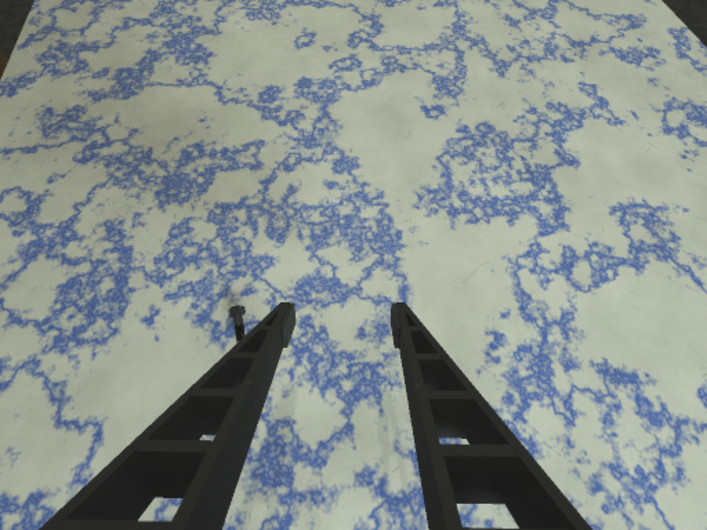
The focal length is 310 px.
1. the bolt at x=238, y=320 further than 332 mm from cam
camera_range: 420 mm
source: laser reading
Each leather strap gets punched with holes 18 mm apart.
yes
